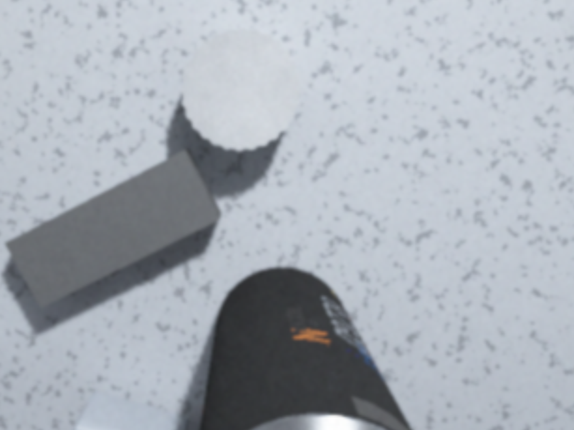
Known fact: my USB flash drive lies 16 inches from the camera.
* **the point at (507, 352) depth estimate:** 10 inches
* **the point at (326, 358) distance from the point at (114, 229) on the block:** 4.3 inches
